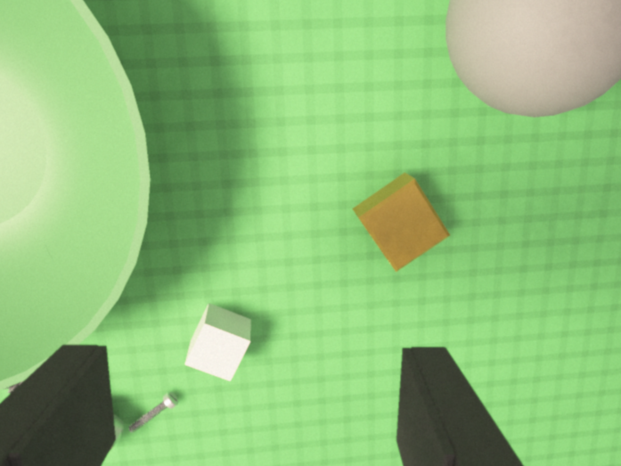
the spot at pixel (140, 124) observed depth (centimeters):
15.7
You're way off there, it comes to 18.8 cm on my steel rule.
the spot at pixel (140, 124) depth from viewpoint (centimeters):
18.8
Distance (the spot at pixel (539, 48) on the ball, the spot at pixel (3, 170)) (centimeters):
24
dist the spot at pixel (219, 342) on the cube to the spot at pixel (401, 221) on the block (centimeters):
11
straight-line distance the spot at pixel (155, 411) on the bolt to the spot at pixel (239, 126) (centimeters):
16.5
